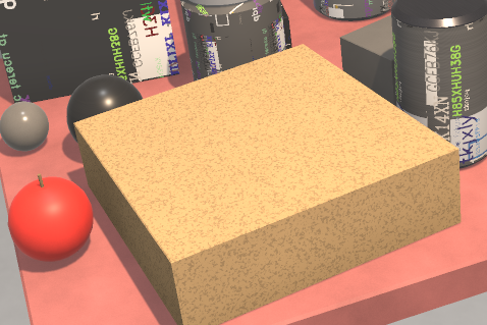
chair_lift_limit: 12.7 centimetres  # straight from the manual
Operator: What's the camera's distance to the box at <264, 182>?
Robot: It's about 58.5 centimetres away.
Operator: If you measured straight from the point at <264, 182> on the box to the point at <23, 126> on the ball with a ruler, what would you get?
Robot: Roughly 25.4 centimetres in a straight line.
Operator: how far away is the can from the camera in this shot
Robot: Roughly 62.1 centimetres from the viewpoint.
